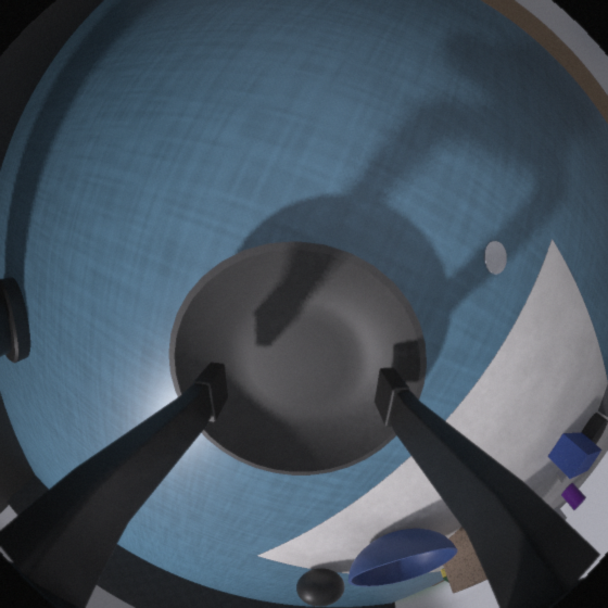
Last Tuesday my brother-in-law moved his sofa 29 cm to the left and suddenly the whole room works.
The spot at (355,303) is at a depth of 10 cm.
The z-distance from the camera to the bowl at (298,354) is 11 cm.
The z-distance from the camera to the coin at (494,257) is 10 cm.
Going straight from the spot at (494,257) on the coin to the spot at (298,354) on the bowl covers 12 cm.
